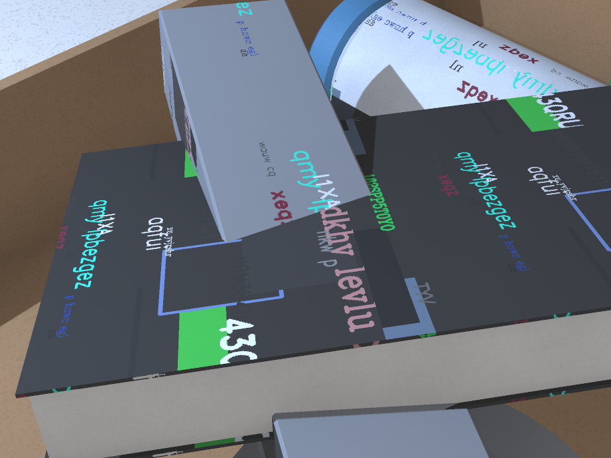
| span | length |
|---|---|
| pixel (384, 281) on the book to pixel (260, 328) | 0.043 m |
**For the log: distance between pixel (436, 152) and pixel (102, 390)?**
approx. 0.168 m

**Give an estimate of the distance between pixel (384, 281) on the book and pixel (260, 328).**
0.043 m

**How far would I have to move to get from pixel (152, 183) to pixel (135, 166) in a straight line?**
approx. 0.02 m

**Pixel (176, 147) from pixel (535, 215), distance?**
approx. 0.159 m

